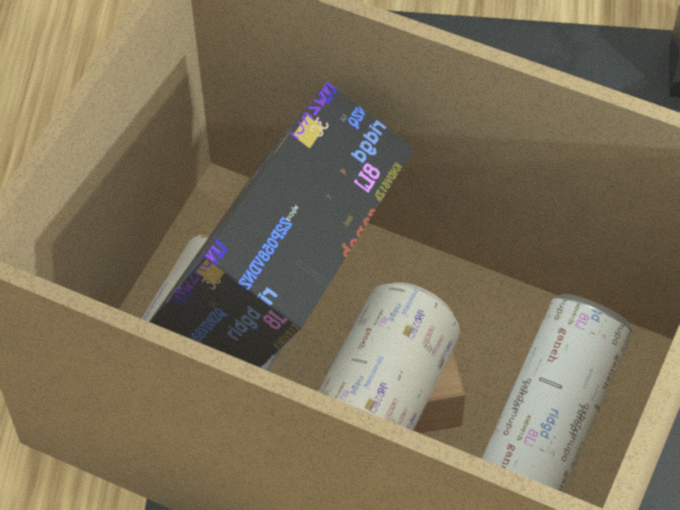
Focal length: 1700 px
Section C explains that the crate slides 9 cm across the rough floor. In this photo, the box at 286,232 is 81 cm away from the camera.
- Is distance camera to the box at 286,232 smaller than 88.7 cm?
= yes
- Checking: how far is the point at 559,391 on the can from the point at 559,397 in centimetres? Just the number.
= 0.3
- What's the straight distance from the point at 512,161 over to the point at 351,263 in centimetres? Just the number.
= 13.7
